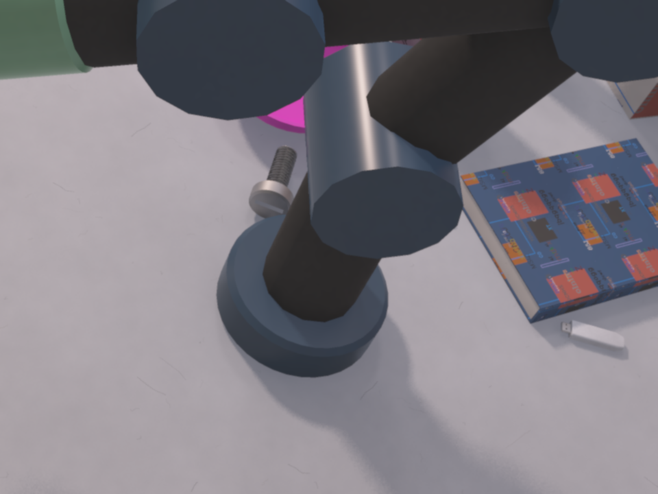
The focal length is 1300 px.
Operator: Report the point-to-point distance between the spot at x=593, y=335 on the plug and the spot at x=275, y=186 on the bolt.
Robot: Roughly 25.4 cm in a straight line.
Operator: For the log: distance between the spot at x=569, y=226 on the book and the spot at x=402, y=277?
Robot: Roughly 14.4 cm.
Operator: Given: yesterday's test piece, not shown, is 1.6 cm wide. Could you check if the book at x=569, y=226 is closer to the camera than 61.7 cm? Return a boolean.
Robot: false
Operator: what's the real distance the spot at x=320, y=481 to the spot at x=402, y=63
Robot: Just about 27.1 cm.
